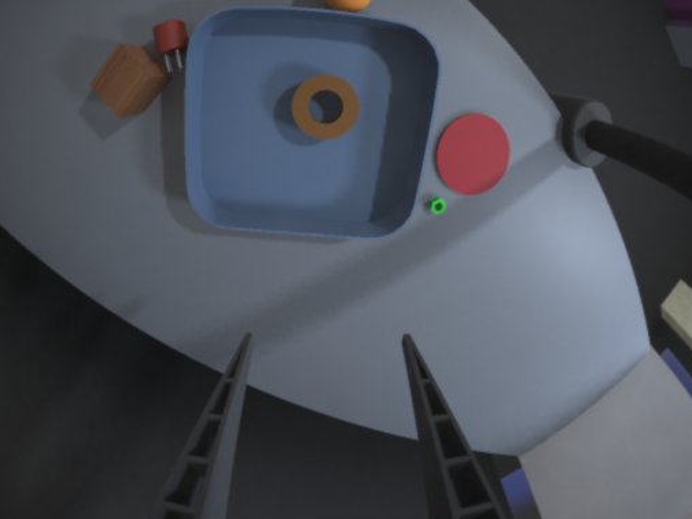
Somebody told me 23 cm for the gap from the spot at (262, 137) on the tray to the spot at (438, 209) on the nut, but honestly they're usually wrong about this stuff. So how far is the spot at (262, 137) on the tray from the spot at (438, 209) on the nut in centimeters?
20
